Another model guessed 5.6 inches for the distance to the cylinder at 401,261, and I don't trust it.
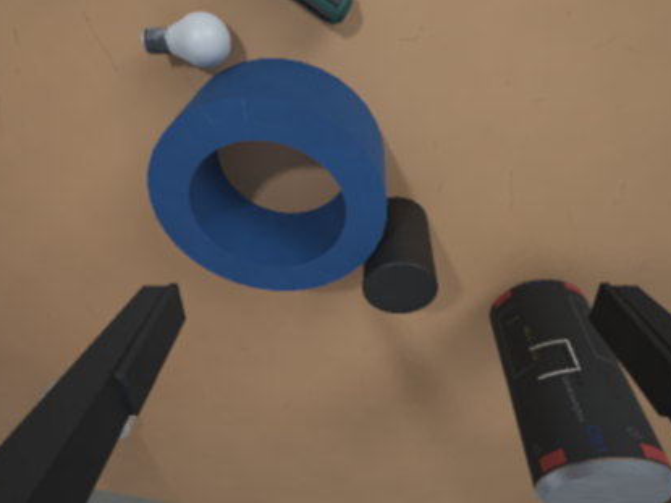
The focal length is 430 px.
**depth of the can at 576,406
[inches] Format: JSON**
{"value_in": 8.8}

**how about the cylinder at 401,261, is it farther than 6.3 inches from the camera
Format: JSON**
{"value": true}

